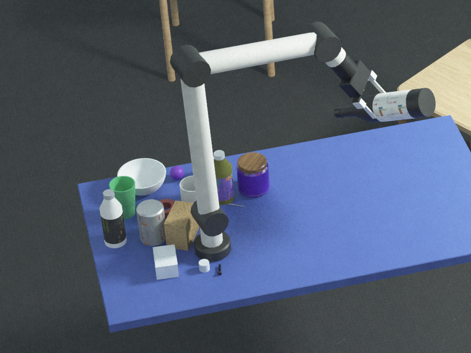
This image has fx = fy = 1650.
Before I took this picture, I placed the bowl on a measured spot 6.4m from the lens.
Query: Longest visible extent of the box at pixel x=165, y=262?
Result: 0.12m
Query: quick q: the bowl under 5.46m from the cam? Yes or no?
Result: no
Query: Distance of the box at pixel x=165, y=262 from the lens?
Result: 5.93m
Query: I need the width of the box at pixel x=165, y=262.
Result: 0.08m
